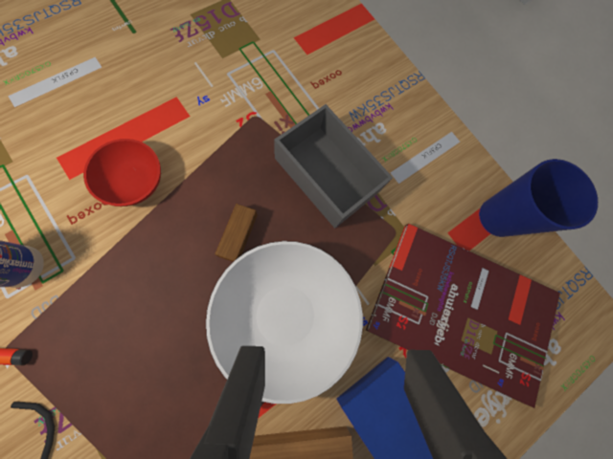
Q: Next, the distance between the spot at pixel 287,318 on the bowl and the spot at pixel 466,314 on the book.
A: Approximately 22.6 centimeters
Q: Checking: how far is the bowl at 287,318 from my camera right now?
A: Approximately 36.7 centimeters
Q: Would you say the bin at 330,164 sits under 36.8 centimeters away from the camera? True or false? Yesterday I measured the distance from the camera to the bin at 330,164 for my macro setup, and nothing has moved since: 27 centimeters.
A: True
